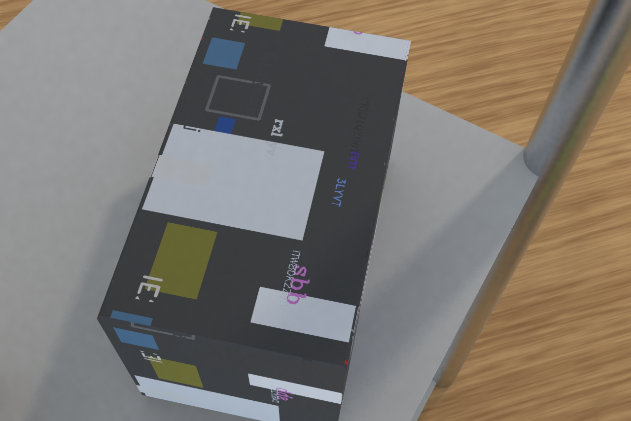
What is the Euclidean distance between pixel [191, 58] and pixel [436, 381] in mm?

317 mm

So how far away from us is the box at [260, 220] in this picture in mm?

228 mm

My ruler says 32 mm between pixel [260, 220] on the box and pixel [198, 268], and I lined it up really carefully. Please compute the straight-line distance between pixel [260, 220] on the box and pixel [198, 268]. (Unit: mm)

32 mm

